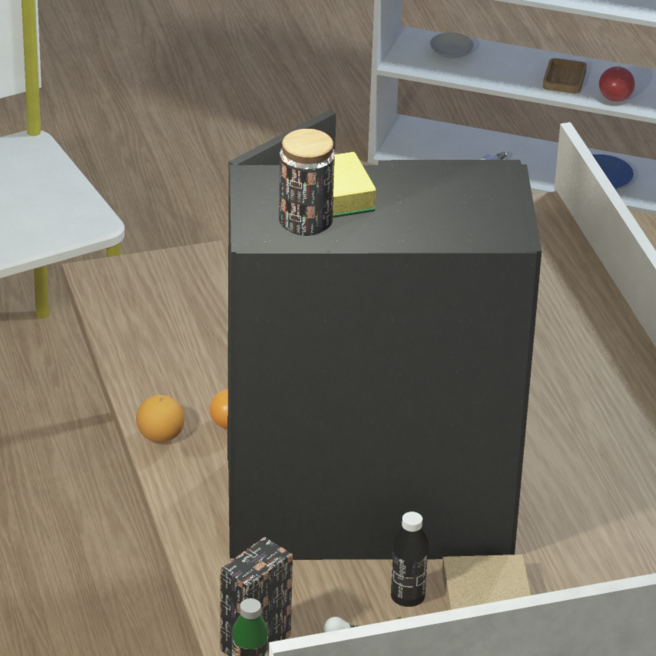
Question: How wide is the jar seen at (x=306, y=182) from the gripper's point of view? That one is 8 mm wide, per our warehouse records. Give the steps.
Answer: 8 mm can't be right, so I'll go by the picture.
Depth ≈ 391.0 cm
Opposite edges: (280, 181), (333, 182)
Size in pixels = √((333 - 280)² + (182 - 181)²) = 53 px
Focal length ≈ 2730 px
True size = depth · size in pixels / focal length = 391.0 · 53 / 2730 = 7.6 cm
